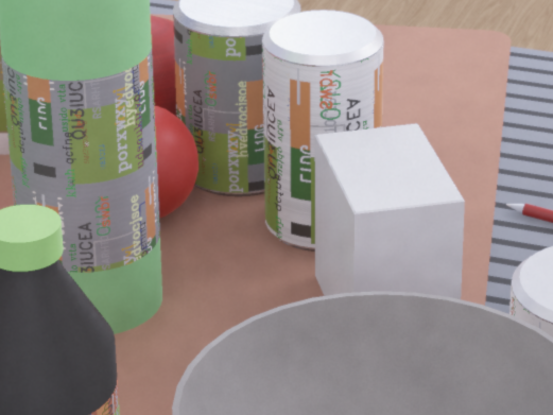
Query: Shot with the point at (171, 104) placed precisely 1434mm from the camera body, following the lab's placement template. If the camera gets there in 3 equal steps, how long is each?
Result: 478mm
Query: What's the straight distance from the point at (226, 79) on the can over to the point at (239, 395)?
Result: About 305mm
